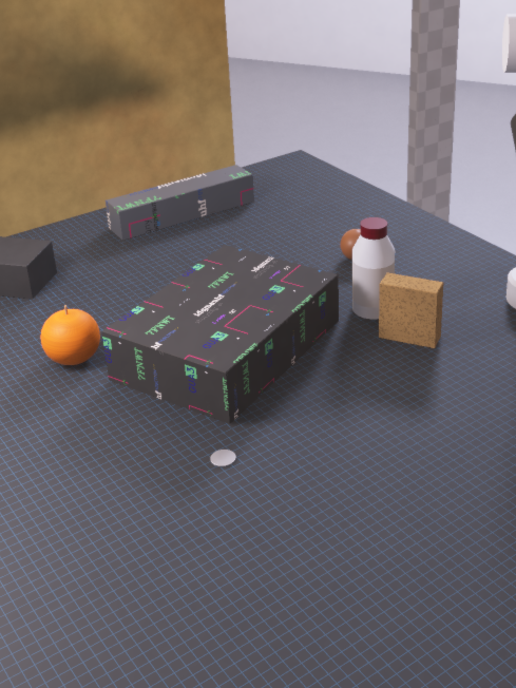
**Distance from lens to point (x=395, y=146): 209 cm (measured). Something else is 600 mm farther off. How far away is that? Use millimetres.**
2690

